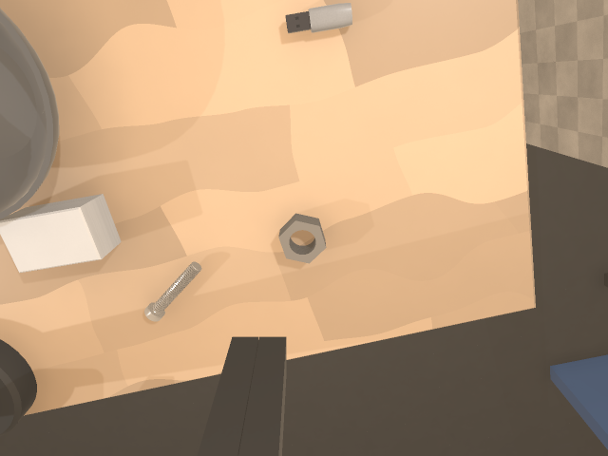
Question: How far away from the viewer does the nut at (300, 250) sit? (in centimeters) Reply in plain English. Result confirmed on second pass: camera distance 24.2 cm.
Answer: The distance from the camera to the nut at (300, 250) is 24.2 centimeters.

